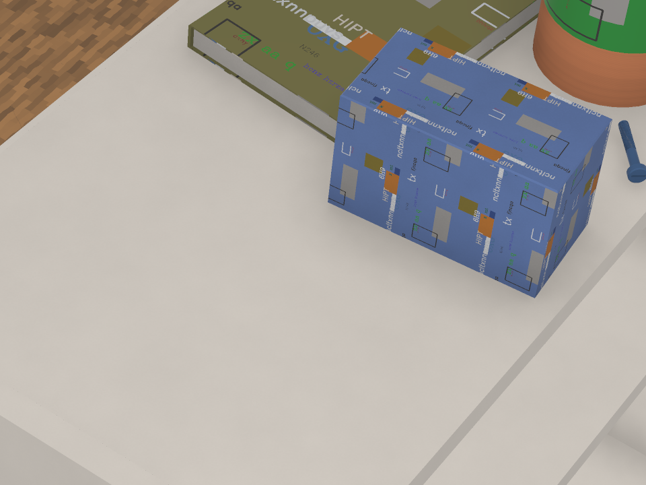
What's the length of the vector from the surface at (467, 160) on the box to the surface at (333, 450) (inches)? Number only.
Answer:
6.3
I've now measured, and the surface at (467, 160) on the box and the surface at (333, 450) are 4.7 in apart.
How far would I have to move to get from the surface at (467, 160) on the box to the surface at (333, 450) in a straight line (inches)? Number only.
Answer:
4.7
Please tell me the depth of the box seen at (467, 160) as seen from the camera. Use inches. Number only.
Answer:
32.5
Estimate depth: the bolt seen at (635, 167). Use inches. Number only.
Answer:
35.3
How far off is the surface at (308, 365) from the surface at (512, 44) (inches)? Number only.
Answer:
8.1
